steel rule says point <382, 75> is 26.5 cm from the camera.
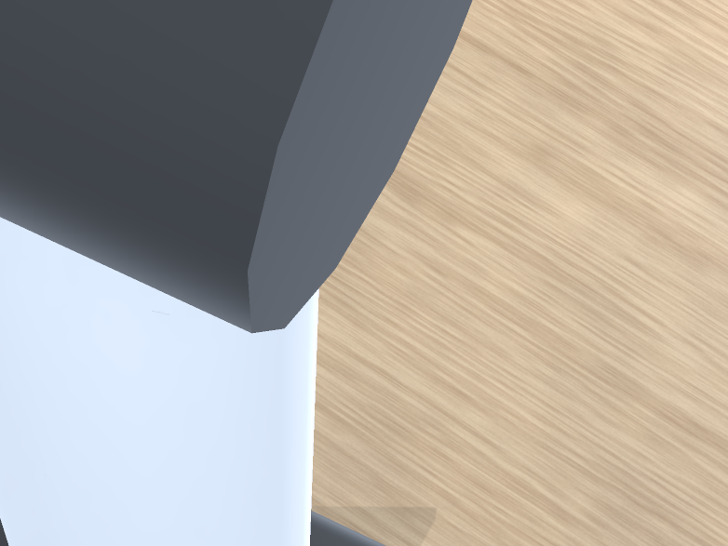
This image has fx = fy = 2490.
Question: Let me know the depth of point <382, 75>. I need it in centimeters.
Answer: 26.5 cm.

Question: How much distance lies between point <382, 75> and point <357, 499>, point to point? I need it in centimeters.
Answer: 47.4 cm.

